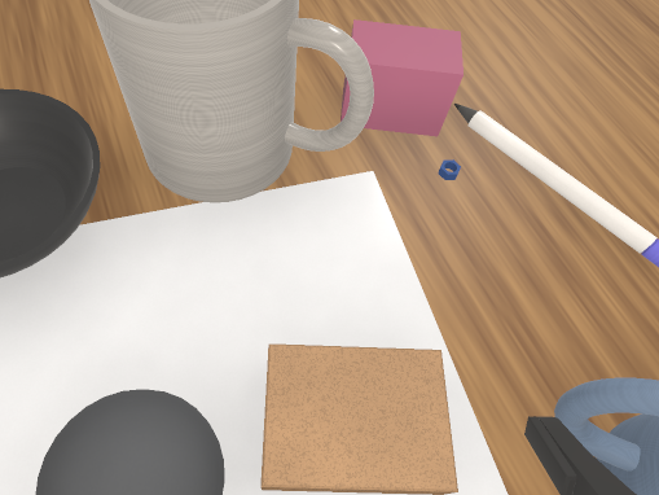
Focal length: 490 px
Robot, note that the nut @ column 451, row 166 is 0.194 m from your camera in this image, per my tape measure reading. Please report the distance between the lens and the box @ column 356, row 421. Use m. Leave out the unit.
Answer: 0.129
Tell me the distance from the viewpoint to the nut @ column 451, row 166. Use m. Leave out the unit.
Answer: 0.194
